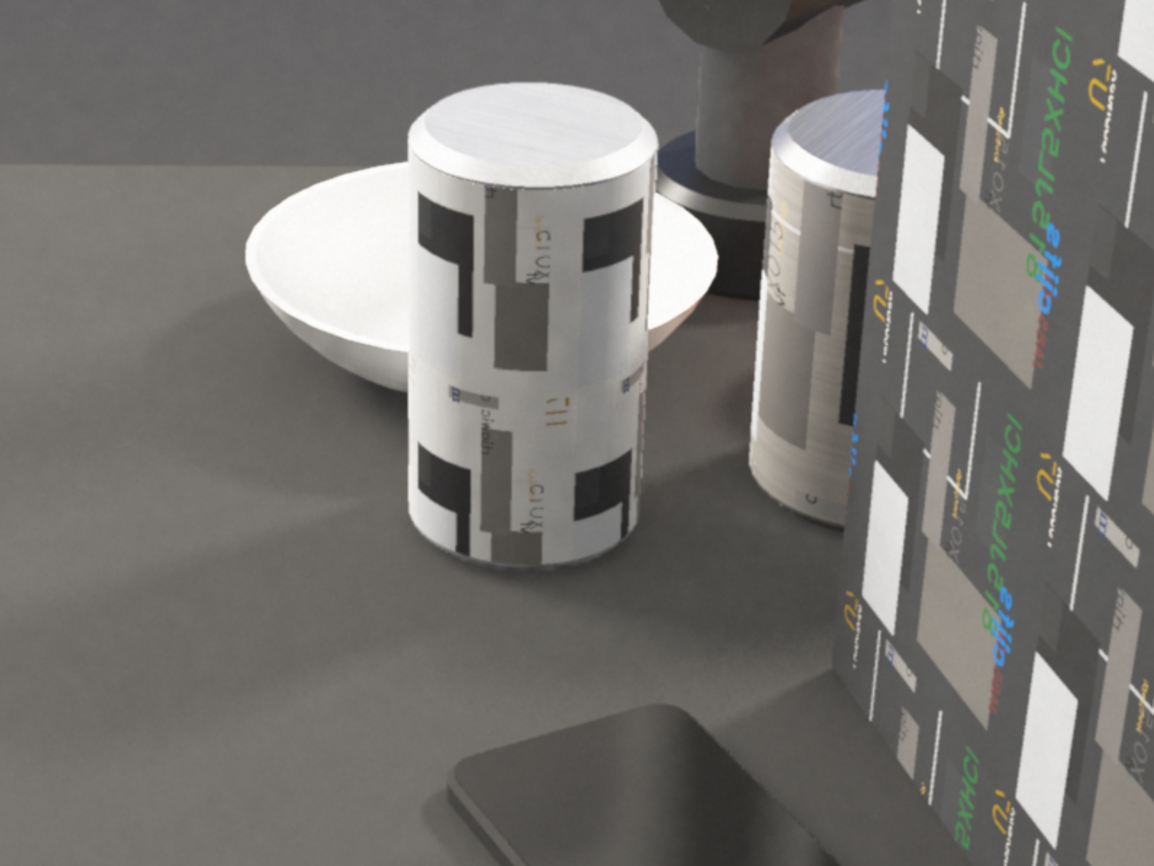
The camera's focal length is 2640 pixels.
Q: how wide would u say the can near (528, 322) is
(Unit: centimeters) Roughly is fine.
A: 6 centimeters.
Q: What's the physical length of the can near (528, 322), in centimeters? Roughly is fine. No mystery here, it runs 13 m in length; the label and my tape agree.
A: Roughly 13 centimeters. The 13 m figure must have the wrong number or unit.
